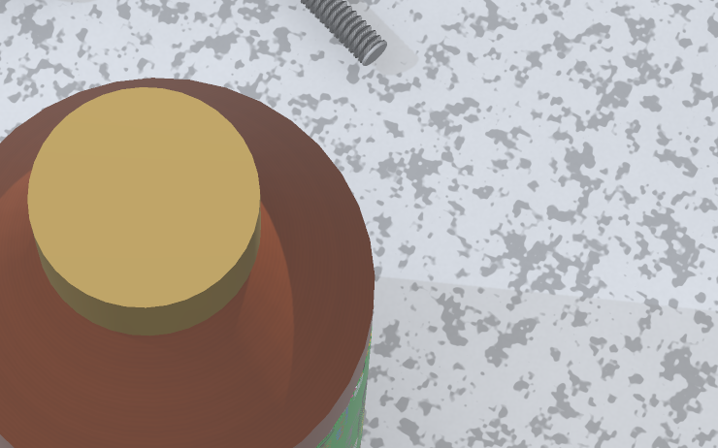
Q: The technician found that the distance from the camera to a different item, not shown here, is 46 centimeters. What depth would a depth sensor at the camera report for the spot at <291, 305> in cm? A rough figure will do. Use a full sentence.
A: The z-distance from the camera to the spot at <291, 305> is 41 centimeters.
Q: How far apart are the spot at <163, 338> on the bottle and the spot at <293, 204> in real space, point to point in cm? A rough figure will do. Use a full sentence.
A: The Euclidean distance from the spot at <163, 338> on the bottle to the spot at <293, 204> measures 3 centimeters.
